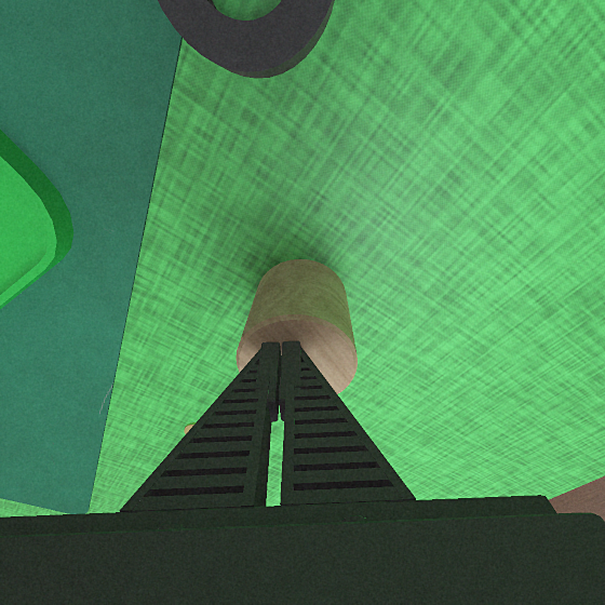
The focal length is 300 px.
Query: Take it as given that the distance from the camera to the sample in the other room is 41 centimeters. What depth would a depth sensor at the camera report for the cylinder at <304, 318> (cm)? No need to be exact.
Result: 11 centimeters
